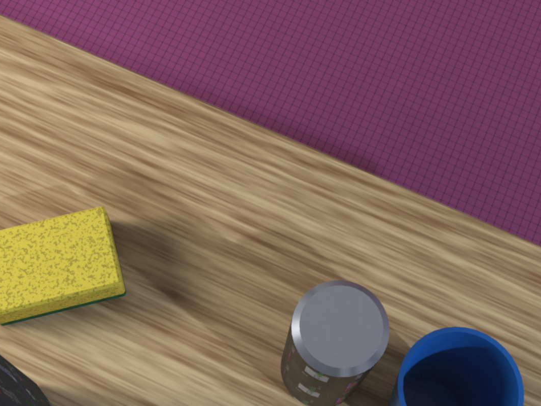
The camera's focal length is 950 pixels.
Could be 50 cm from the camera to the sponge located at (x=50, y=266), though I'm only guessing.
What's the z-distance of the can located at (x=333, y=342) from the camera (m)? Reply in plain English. Approximately 0.505 m.
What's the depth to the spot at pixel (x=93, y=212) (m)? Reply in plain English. Roughly 0.632 m.
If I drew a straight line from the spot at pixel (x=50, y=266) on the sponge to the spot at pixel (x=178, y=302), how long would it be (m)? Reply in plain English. Around 0.09 m.
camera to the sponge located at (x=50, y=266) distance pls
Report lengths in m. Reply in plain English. Close to 0.618 m.
